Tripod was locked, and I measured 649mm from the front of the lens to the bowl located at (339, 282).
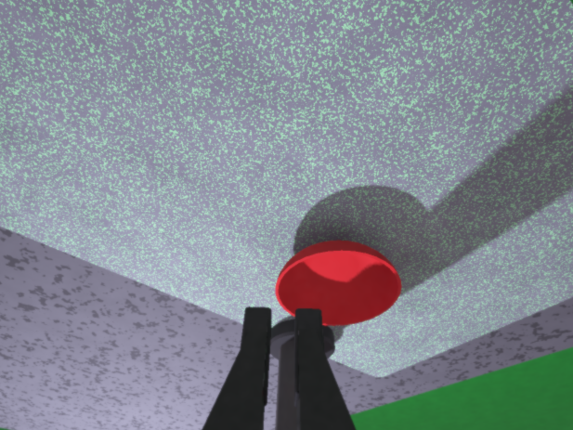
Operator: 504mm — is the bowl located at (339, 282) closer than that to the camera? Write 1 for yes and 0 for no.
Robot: 0
